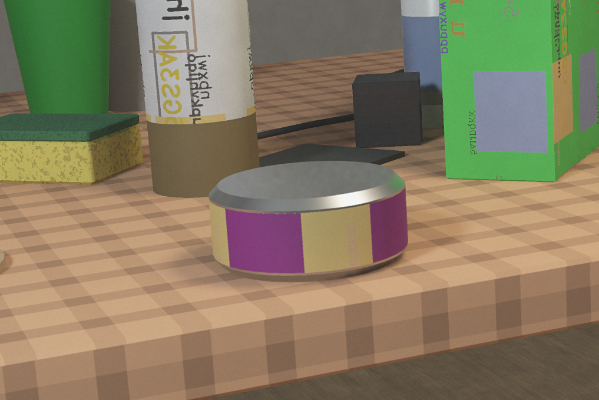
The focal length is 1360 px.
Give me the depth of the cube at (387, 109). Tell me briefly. The cube at (387, 109) is at a depth of 32.7 inches.
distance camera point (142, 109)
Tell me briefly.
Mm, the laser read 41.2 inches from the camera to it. Along the camera's viewing axis, point (142, 109) is 41.2 inches out.
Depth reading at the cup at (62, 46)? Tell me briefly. The camera depth at the cup at (62, 46) is 37.6 inches.
